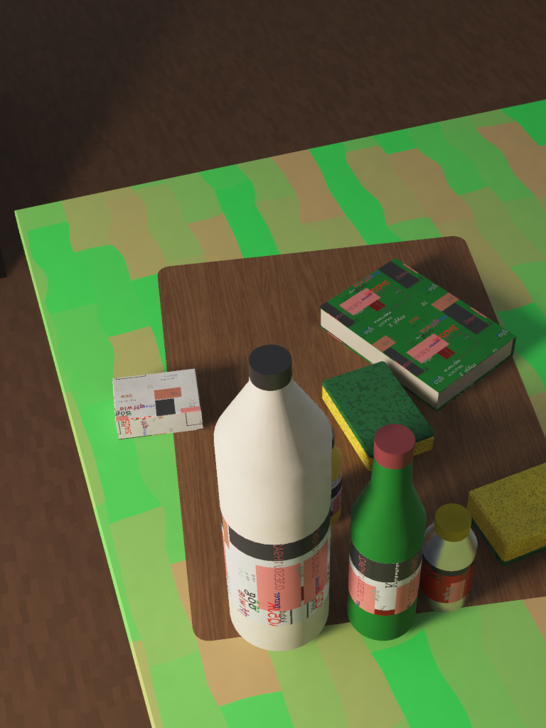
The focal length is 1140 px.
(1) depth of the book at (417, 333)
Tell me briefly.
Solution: Around 47.7 inches.
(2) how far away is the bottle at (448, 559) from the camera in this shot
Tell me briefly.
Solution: It's roughly 37.4 inches from the lens.
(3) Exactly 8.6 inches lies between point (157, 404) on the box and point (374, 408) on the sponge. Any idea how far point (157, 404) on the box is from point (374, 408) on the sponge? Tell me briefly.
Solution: 8.6 inches
